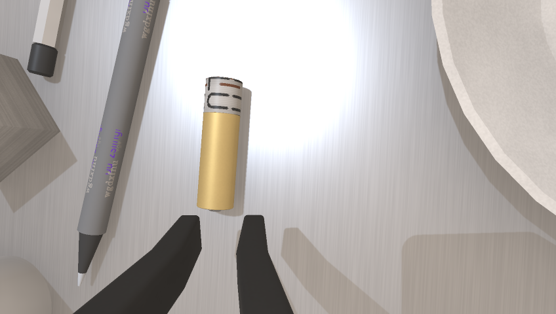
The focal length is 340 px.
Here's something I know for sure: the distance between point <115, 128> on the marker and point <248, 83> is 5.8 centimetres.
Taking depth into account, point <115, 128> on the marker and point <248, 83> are 5.8 centimetres apart.
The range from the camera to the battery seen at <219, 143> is 12.5 centimetres.
